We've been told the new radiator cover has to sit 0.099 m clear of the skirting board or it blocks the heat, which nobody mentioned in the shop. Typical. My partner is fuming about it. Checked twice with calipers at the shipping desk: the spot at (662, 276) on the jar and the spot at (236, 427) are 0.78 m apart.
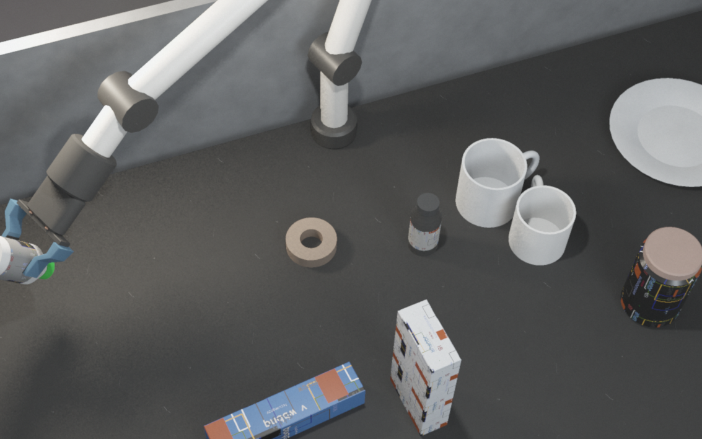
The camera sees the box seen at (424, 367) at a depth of 1.76 m.
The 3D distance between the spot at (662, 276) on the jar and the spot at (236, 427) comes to 0.78 m.
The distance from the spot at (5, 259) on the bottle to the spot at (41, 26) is 2.03 m.
